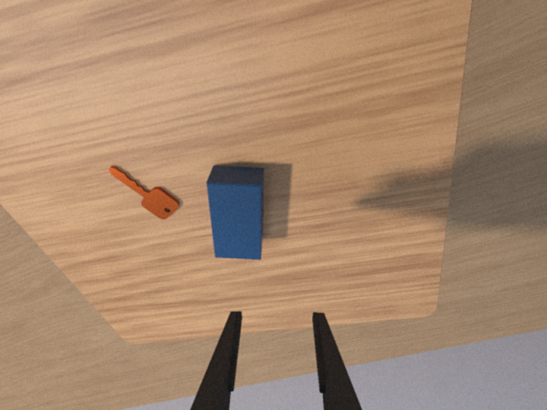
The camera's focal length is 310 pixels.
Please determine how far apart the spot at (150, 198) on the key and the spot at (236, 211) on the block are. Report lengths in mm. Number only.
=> 61
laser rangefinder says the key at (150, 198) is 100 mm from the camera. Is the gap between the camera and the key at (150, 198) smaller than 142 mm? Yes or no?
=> Yes
